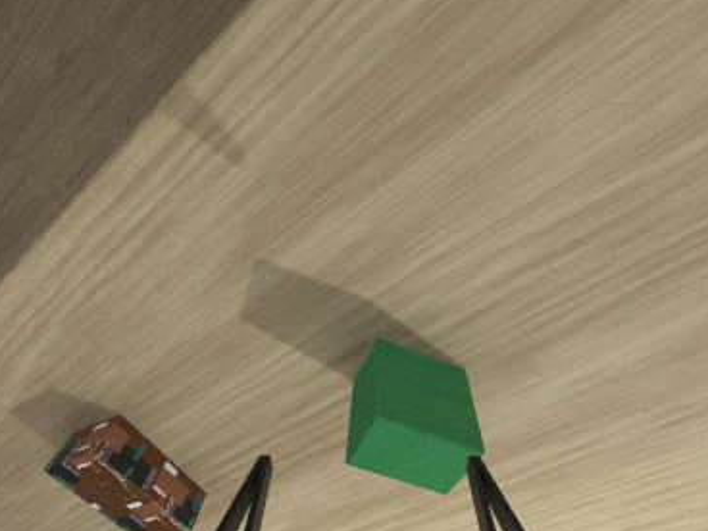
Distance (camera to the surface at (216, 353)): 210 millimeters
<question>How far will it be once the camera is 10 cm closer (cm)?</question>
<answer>11 cm</answer>
